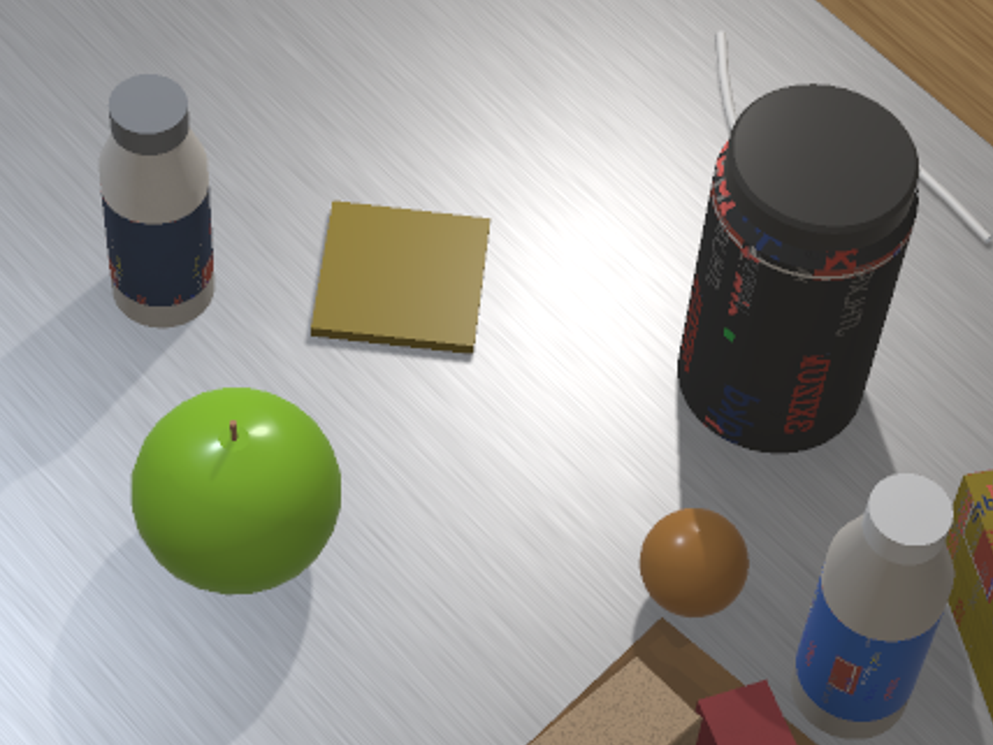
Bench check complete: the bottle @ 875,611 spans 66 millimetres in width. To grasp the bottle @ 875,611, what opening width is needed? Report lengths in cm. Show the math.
Real size = 6.6 cm (your figure)
So the width is 6.6 cm.
